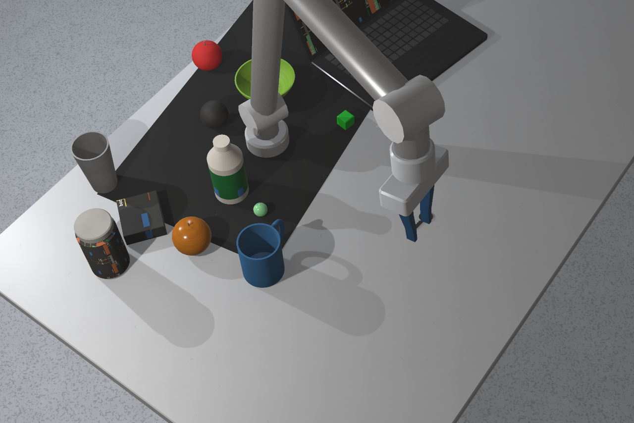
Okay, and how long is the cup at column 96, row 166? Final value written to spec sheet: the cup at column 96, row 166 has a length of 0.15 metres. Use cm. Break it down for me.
True size = 15.0 cm, as given
So the length is 15.0 cm.
